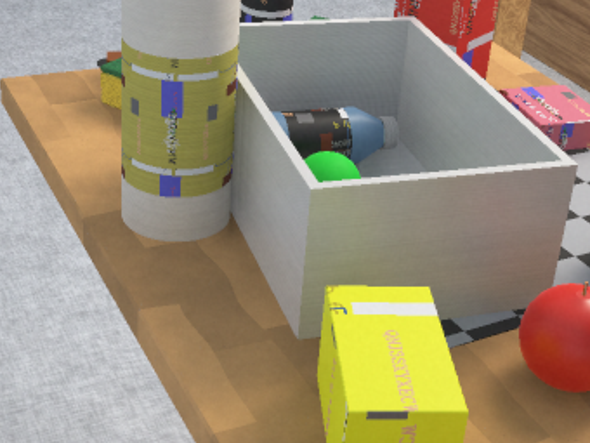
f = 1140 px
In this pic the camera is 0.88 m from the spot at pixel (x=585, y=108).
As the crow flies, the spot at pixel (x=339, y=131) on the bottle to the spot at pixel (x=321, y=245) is 0.197 m.
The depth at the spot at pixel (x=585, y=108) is 0.88 m.
